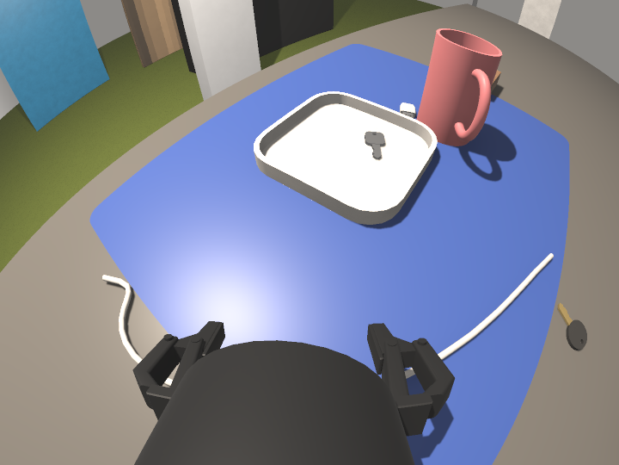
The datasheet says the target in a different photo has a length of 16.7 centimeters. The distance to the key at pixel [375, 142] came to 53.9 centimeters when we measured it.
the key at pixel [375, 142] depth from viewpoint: 53.9 centimeters
